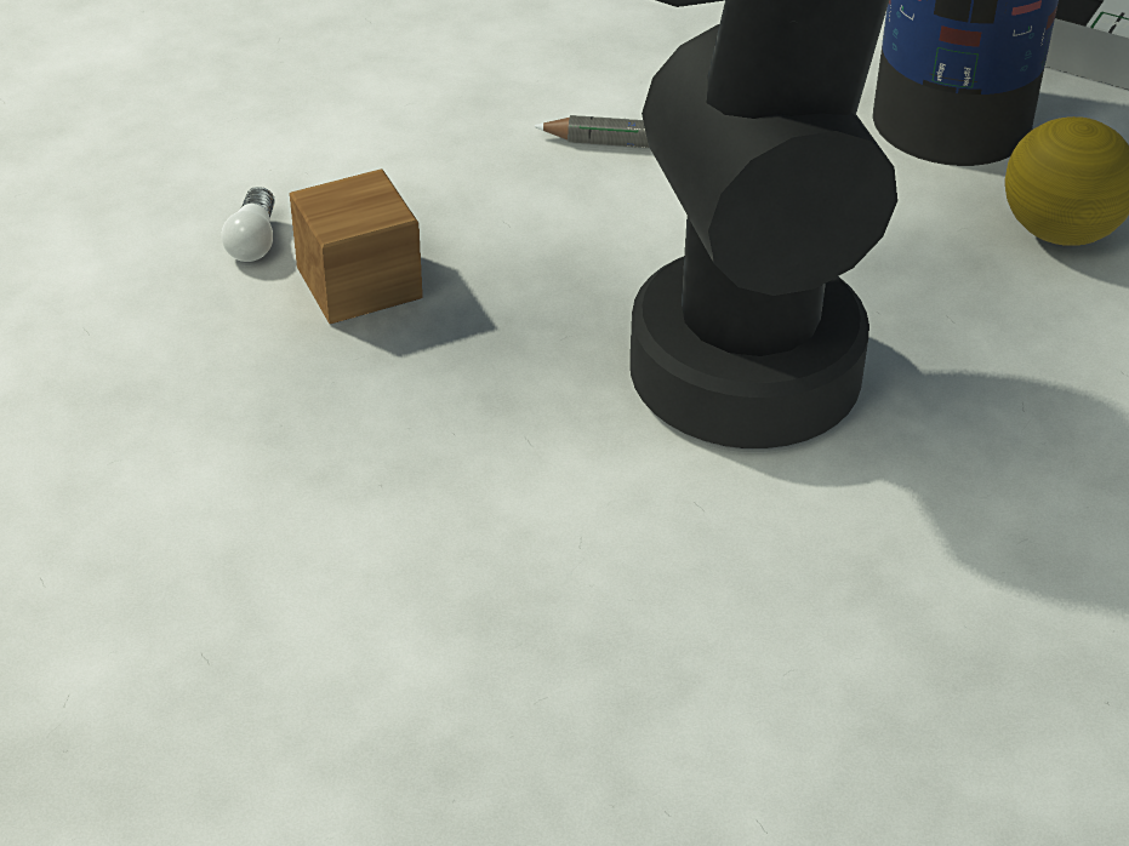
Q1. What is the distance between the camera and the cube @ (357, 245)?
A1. 78.3 cm

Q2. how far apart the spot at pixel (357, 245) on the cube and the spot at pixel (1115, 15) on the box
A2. 41.4 cm

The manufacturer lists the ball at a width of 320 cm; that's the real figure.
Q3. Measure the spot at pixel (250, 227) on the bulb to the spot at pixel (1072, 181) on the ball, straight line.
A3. 35.5 cm

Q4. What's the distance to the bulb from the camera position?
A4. 82.4 cm

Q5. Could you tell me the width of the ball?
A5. 320 cm can't be right. It looks like about 5.5 cm.

